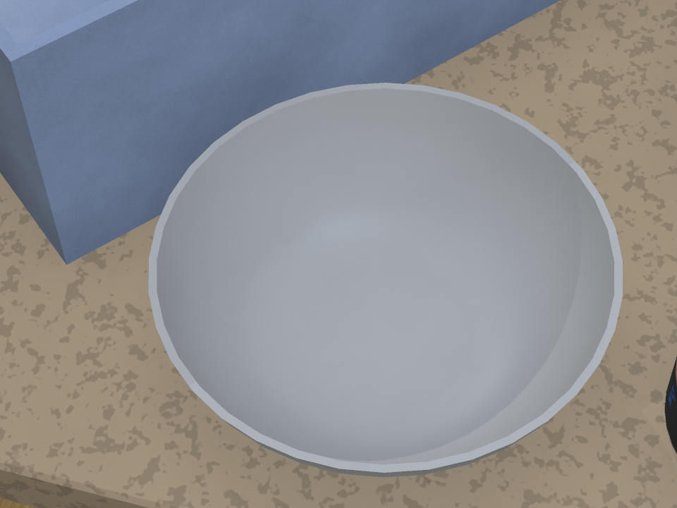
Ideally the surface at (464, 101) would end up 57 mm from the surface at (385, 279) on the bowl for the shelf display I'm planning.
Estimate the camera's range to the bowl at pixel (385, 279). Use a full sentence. The range from the camera to the bowl at pixel (385, 279) is 621 mm.
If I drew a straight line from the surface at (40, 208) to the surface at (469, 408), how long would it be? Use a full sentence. Measured point to point, the surface at (40, 208) and the surface at (469, 408) are 186 mm apart.
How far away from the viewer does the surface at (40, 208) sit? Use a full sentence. Relative to the camera, the surface at (40, 208) sits at a depth of 621 mm.
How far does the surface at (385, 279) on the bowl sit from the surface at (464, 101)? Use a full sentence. Measured point to point, the surface at (385, 279) on the bowl and the surface at (464, 101) are 76 mm apart.
